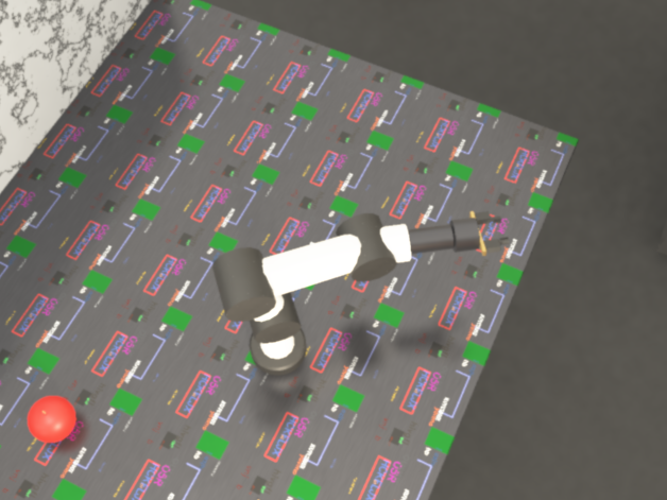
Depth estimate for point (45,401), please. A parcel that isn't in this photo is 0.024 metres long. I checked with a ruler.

1.42 metres

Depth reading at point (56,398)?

1.43 metres

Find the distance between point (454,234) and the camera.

1.36 metres

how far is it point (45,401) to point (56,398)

0.02 metres

